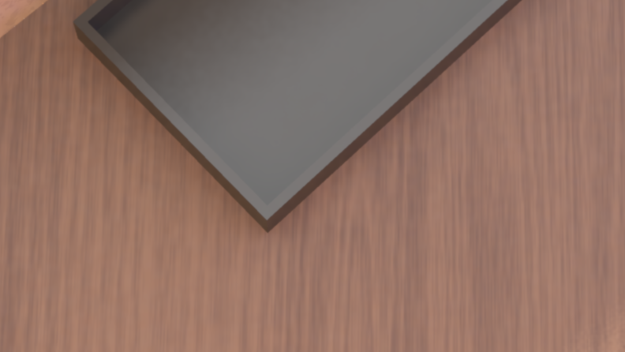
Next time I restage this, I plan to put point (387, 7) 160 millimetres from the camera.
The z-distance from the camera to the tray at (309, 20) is 662 millimetres.
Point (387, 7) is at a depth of 663 millimetres.
